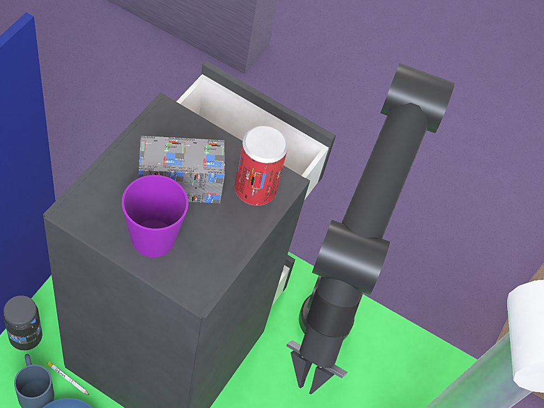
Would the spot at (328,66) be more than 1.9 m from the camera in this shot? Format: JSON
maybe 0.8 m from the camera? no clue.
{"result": true}
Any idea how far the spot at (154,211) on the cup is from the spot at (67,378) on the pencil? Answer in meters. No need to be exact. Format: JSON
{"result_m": 0.6}
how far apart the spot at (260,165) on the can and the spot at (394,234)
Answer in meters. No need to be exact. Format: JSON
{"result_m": 1.8}
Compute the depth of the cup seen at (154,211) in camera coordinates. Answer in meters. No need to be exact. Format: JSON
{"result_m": 1.3}
